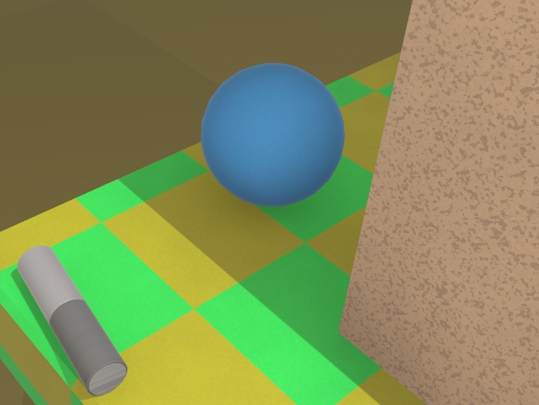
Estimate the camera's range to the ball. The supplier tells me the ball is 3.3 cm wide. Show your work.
Actual size ≈ 3.3 cm (from the question)
Edges: (222, 185), (323, 84)
Size in the image = √((323 - 222)² + (185 - 84)²) = 143 px
Focal length ≈ 800 px
Distance = focal length × actual size / size in the image = 800 × 3.3 / 143 = 18.5 cm
